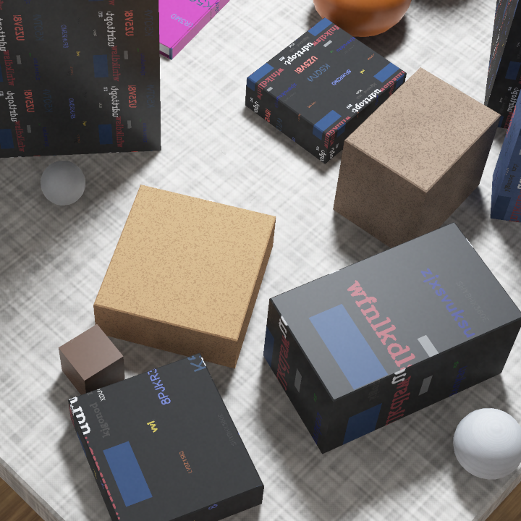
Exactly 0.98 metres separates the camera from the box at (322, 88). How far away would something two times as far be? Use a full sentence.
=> That would be 1.96 metres.
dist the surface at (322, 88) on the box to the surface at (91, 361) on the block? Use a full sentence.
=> The 3D distance between the surface at (322, 88) on the box and the surface at (91, 361) on the block comes to 0.289 metres.
